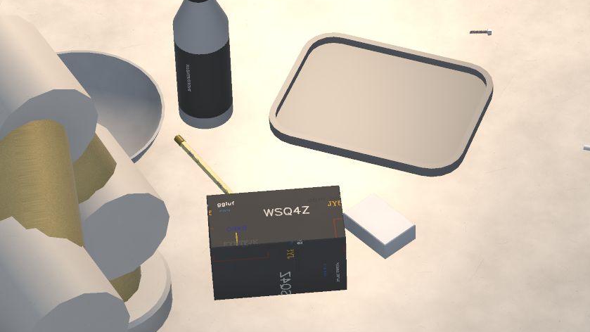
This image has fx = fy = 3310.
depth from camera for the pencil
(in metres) 3.35 meters
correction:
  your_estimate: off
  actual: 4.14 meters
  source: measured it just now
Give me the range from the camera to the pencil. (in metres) 4.14 meters
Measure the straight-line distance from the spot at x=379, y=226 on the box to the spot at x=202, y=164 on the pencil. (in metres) 0.25 meters
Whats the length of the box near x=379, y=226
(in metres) 0.08 meters
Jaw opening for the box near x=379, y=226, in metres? 0.06 meters
